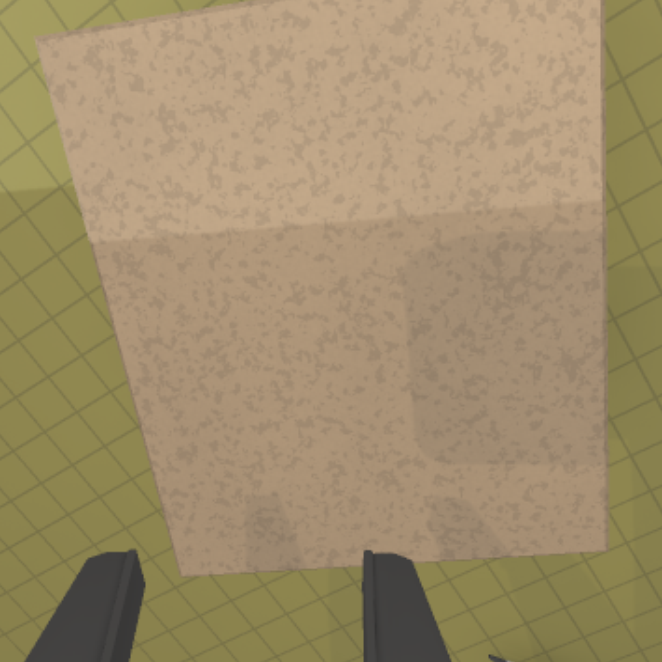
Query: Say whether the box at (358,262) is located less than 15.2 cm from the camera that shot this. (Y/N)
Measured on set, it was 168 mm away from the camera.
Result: N
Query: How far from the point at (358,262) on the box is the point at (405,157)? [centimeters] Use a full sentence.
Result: The straight-line distance between the point at (358,262) on the box and the point at (405,157) is 2.3 cm.
